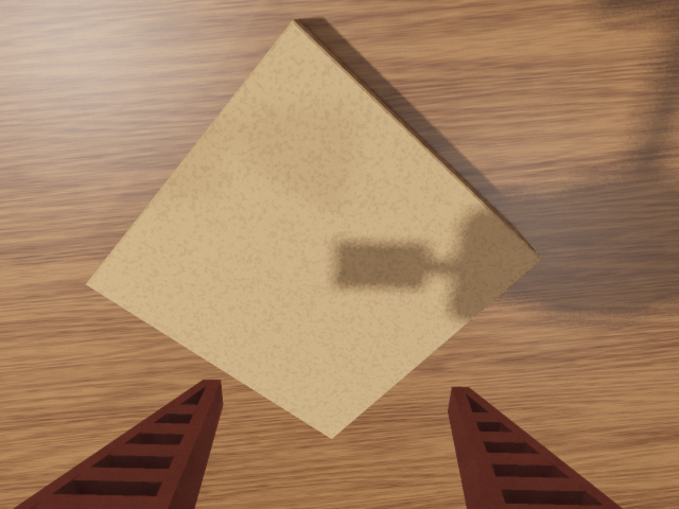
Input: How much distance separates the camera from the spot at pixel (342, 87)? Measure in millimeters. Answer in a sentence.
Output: I'd say 180 mm.
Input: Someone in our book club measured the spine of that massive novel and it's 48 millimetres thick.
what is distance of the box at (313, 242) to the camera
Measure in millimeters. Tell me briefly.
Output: Somewhere near 207 mm.
